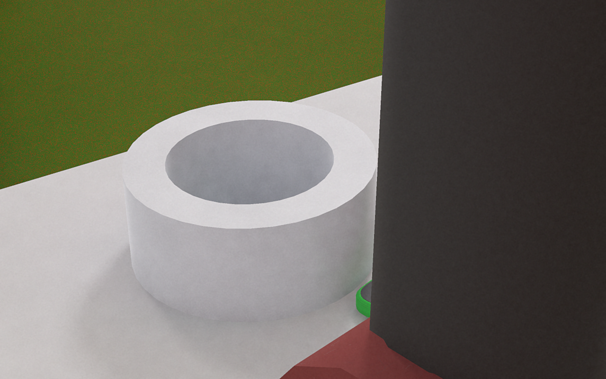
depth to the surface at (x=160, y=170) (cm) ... 65.2
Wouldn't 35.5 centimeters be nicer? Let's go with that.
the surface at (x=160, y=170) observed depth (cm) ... 65.2
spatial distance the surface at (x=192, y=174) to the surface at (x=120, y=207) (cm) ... 4.9
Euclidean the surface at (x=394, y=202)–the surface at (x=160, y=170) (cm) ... 31.7
